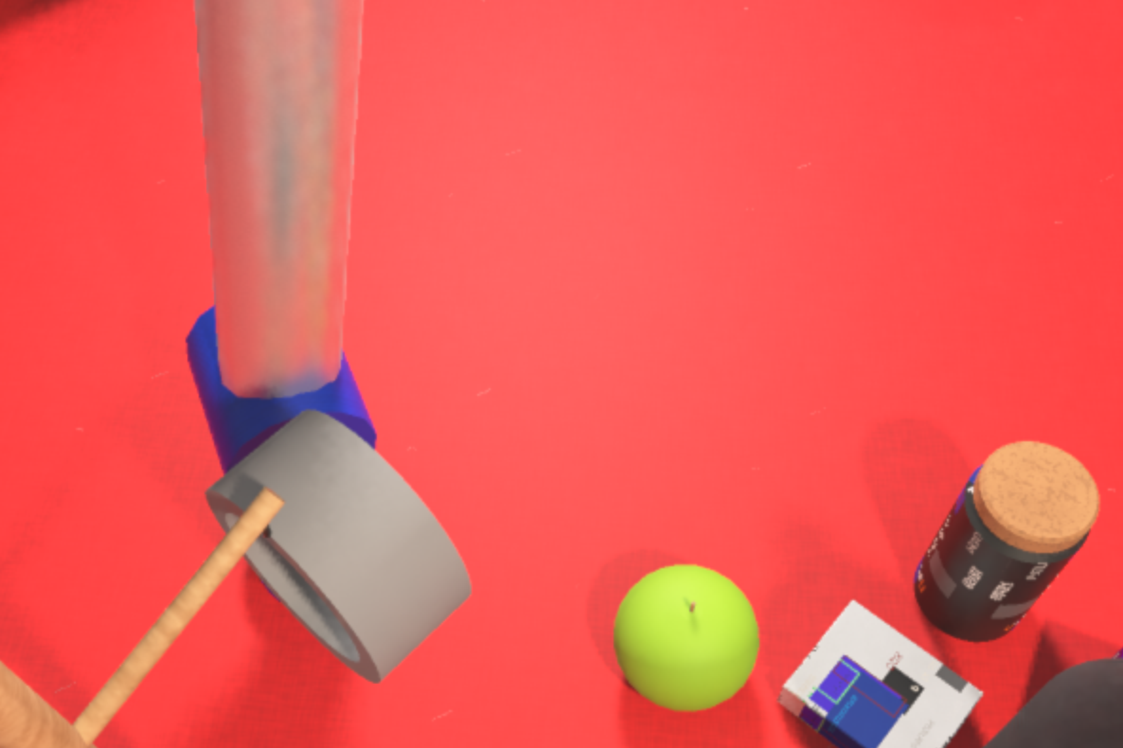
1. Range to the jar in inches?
23.9 inches.
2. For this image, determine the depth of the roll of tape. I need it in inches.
16.3 inches.
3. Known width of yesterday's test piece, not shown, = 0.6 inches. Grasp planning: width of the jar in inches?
2.5 inches.
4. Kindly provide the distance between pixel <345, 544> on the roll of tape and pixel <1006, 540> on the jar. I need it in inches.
14.4 inches.
